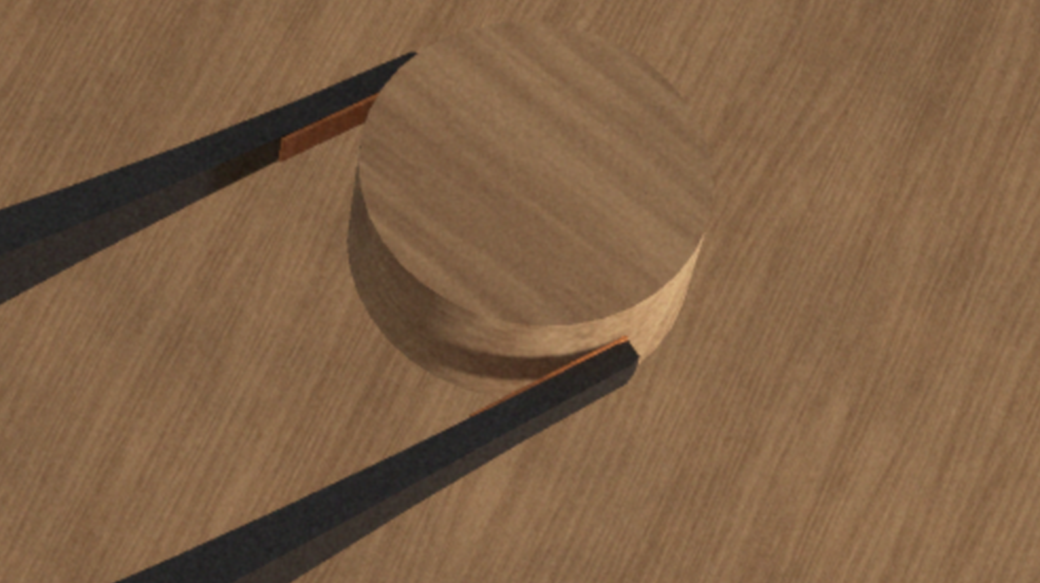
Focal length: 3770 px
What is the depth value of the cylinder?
49.7cm.
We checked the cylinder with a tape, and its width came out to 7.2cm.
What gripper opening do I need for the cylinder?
7.2cm.
